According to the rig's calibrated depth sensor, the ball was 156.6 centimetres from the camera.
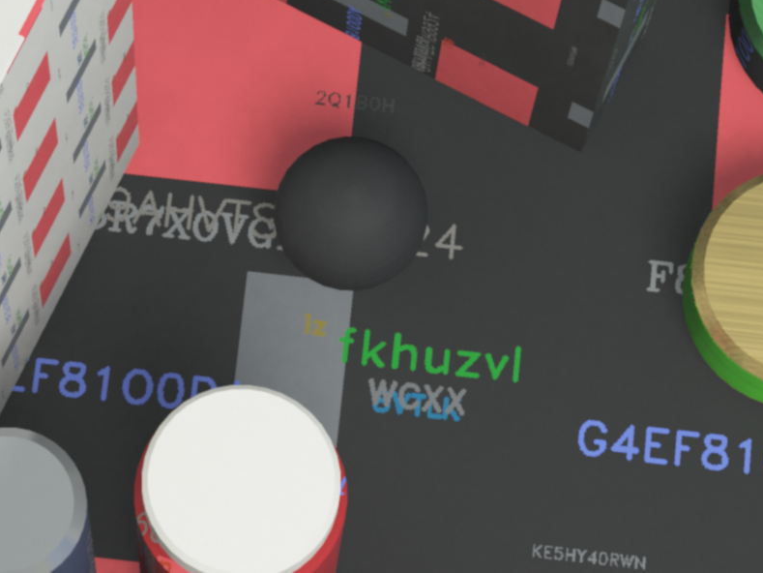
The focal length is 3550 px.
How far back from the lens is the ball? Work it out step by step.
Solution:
Distance from the camera = 156.6 cm (given)
So the depth is 156.6 cm.
